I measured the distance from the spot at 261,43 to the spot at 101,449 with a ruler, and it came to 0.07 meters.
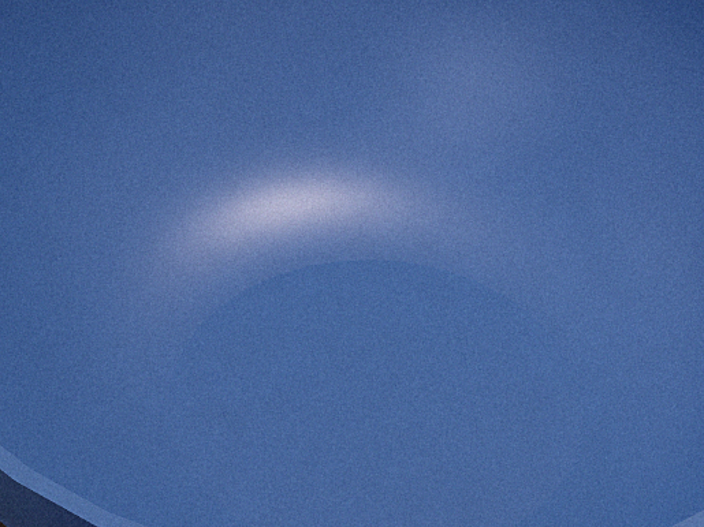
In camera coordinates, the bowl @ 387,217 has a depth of 0.67 meters.
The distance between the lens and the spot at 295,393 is 0.64 meters.
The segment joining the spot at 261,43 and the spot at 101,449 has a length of 0.07 meters.
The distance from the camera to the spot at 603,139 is 0.66 meters.
